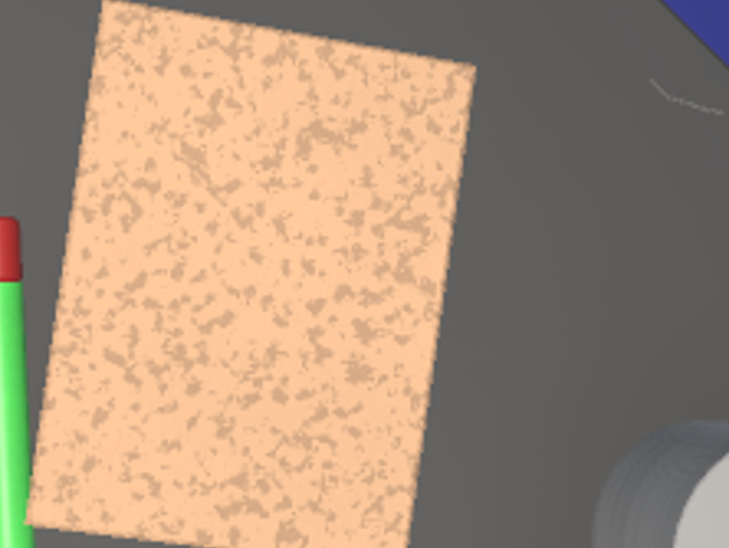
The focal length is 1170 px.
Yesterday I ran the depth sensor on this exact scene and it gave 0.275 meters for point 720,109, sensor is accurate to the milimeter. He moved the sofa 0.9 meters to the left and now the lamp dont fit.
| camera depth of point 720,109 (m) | 0.275 |
